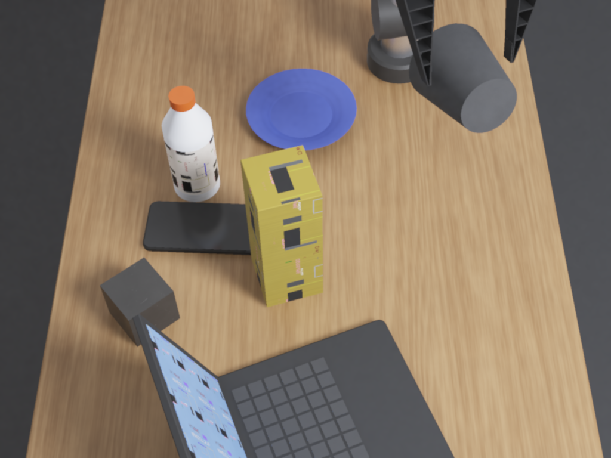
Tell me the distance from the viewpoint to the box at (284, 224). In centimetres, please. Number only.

103.7

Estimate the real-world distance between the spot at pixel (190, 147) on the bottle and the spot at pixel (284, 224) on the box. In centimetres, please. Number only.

19.9

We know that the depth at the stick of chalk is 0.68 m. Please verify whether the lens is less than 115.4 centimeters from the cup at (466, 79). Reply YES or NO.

YES

